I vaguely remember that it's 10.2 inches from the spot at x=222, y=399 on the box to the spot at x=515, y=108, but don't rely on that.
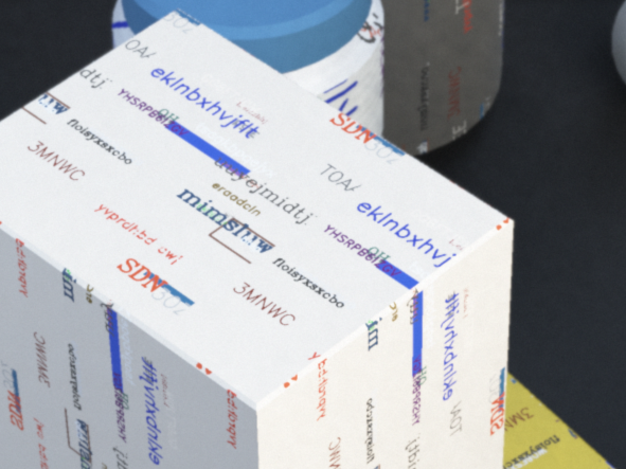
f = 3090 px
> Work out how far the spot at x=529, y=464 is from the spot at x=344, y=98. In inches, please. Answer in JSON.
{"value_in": 4.2}
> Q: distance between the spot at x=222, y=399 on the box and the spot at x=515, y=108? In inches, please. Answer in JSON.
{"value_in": 12.5}
